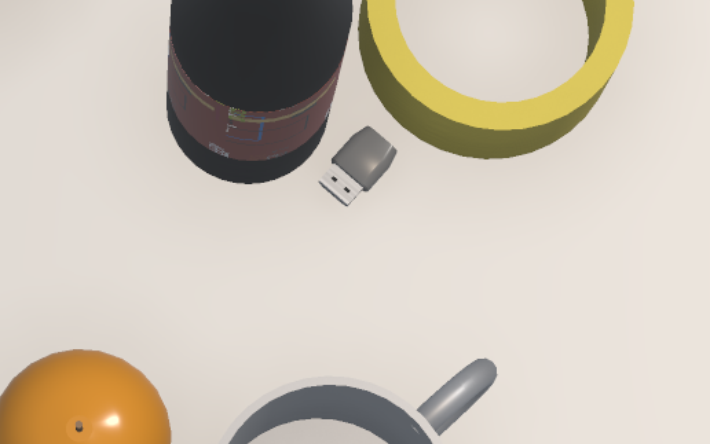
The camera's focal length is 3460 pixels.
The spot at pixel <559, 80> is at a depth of 128.2 cm.
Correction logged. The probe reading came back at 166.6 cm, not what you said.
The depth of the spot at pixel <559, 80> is 166.6 cm.
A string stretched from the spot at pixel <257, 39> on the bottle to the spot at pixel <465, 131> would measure 19.8 cm.
